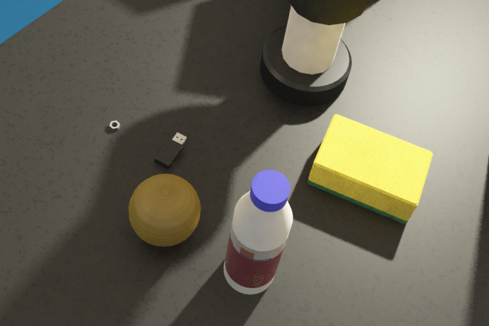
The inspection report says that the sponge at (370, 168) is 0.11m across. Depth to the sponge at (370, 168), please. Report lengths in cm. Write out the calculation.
True size = 11.0 cm (given)
Edge pixels: (320, 147), (422, 189)
Size in the image = √((422 - 320)² + (189 - 147)²) = 110 px
Focal length ≈ 690 px
Distance = focal length × true size / size in the image = 690 × 11.0 / 110 = 69.0 cm
